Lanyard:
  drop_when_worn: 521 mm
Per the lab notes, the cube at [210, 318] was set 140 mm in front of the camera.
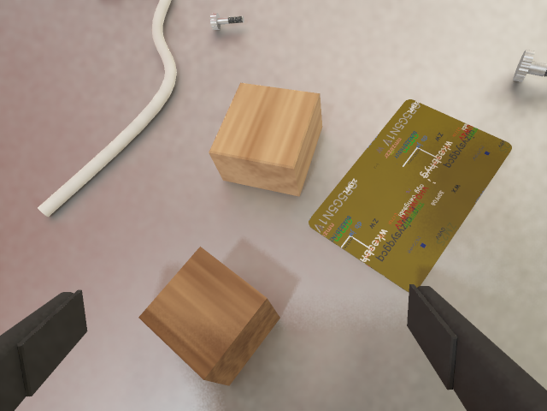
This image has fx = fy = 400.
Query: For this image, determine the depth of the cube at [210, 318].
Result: 140 mm
